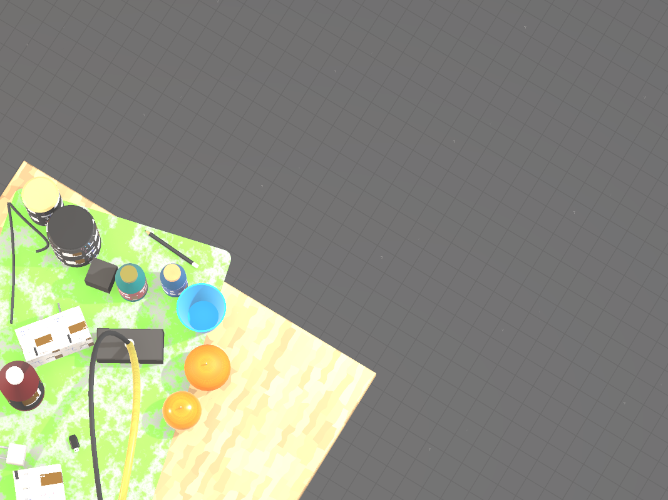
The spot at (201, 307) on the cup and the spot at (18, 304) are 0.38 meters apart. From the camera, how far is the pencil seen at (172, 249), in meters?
~5.88 meters
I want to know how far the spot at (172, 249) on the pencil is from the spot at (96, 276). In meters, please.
~0.17 meters
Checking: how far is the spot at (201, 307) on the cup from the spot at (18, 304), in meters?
0.38 meters
